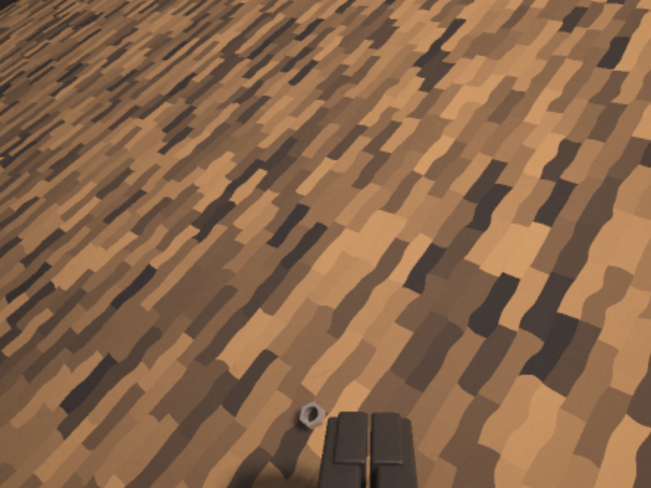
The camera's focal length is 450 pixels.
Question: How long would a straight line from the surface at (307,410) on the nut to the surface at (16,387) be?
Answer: Approx. 179 millimetres.

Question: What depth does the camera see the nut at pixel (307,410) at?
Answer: Approx. 199 millimetres.

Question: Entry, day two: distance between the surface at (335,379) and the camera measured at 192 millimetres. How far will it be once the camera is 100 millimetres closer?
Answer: 92 millimetres.

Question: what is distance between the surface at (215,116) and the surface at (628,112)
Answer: Approx. 273 millimetres.

